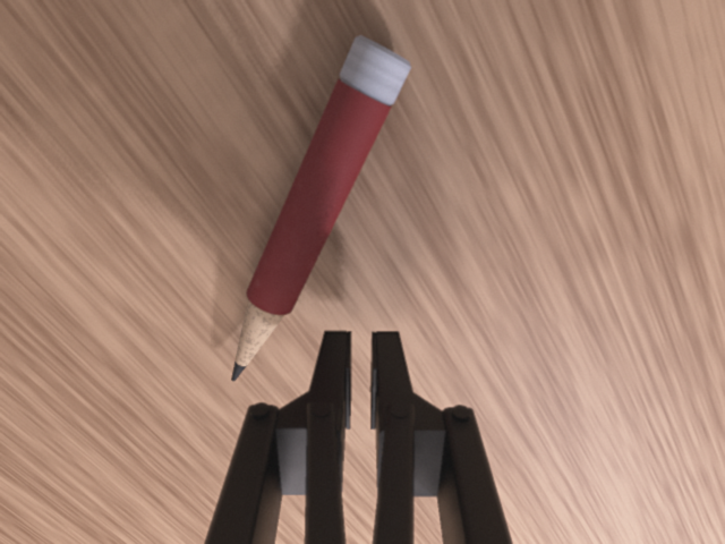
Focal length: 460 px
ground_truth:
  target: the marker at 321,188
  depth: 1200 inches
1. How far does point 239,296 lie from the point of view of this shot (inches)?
Maybe 6.6 inches.
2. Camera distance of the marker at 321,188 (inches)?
Roughly 5.3 inches. The 1200 inches figure must have the wrong number or unit.
